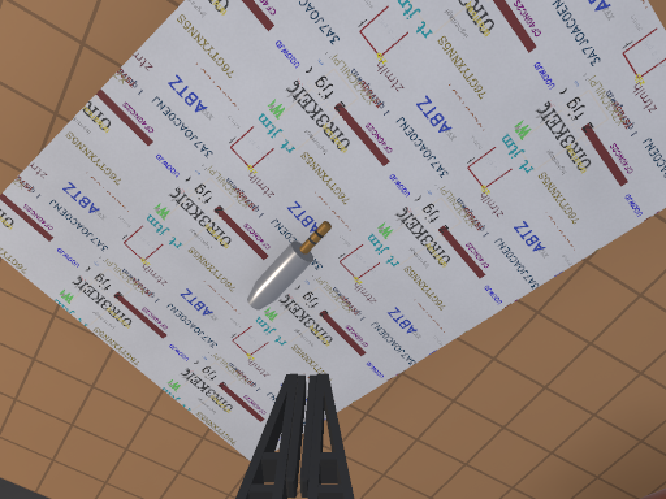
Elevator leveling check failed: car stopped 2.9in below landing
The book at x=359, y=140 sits 7.3in from the camera.
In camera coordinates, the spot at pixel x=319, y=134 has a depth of 7.3in.
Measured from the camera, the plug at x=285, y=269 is 7.8in away.
